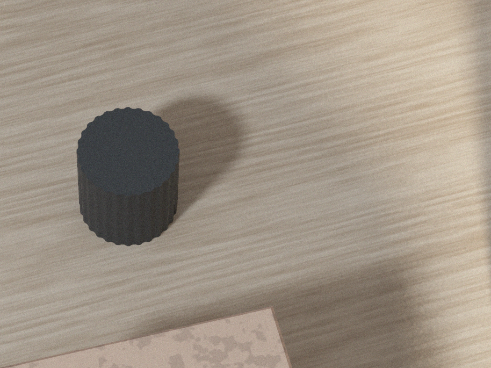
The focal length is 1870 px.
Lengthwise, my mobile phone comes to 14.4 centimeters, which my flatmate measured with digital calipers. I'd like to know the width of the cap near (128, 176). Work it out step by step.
Depth ~ 48.6 cm
Edges: (77, 176), (178, 176)
Size in pixels = 178 - 77 = 101 px
Physical size = depth * size in pixels / focal length = 48.6 * 101 / 1870 = 2.6 cm
